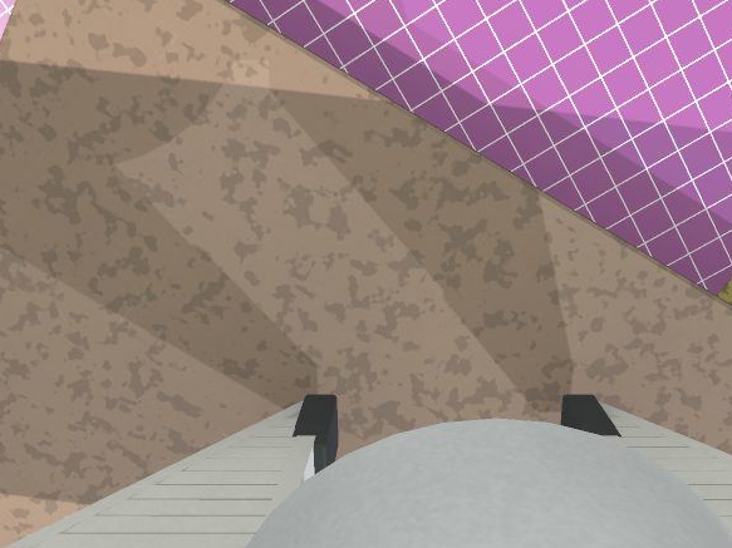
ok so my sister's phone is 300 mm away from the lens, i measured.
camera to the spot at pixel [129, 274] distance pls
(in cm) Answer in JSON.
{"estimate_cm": 13.2}
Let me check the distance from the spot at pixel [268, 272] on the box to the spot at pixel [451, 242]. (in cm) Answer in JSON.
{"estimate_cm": 3.8}
